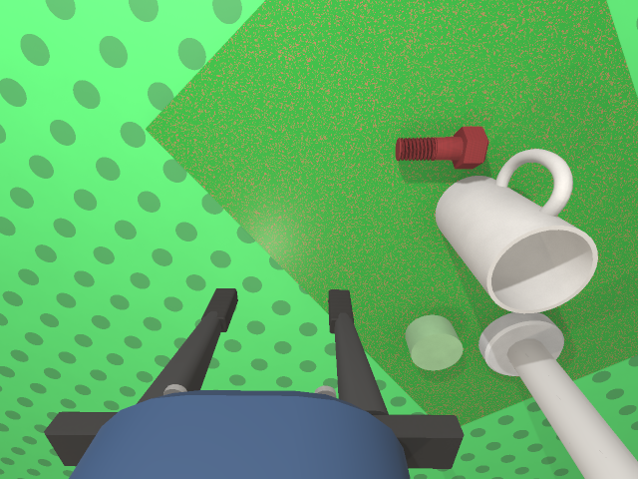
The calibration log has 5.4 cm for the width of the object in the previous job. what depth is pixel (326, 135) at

28.2 cm.

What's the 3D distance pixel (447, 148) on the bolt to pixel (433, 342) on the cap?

21.4 cm.

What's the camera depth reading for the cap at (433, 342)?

35.1 cm.

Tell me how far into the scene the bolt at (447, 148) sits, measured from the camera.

26 cm.

